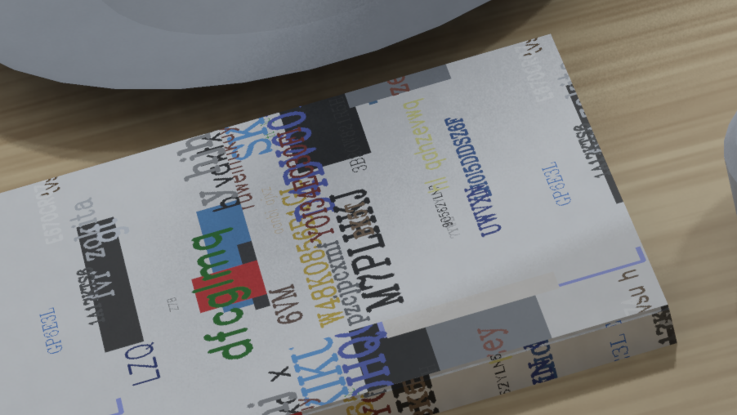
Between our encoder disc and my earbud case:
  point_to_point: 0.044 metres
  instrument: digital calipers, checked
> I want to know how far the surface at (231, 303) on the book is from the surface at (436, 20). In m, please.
0.14 metres
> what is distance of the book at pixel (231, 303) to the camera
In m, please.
1.28 metres
